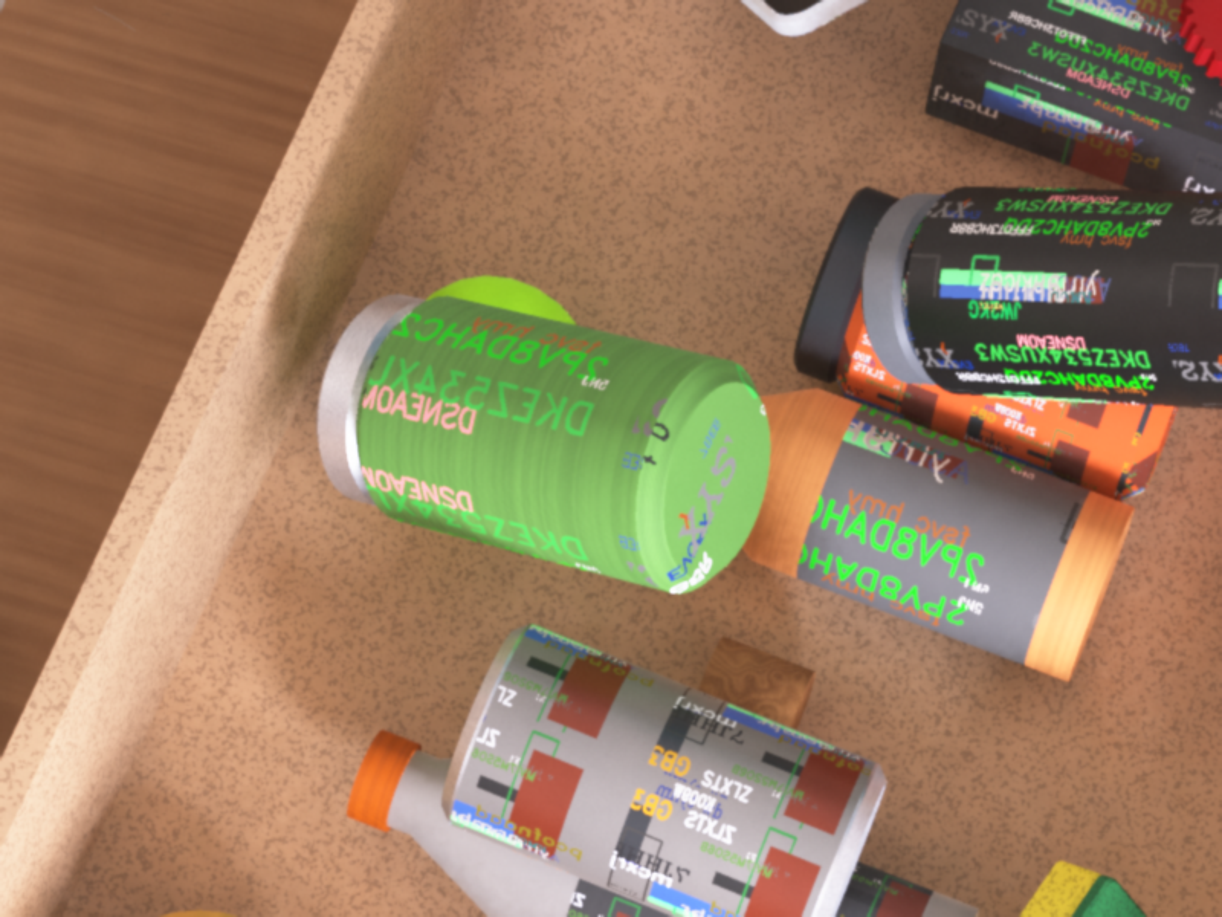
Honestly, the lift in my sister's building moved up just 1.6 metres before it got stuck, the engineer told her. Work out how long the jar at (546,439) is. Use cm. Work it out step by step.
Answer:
Depth ≈ 141.6 cm
Endpoints: (321, 389), (764, 490)
Span in pixels = sqrt((764 - 321)^2 + (490 - 389)^2) = 454 px
Focal length ≈ 4620 px
Actual span = depth * span in pixels / focal length = 141.6 * 454 / 4620 = 13.9 cm
